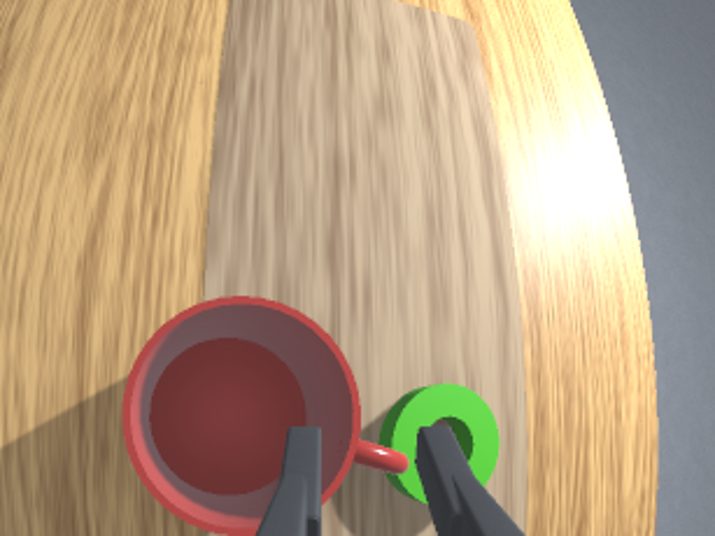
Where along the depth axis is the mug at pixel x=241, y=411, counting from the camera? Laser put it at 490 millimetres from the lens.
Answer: 490 millimetres
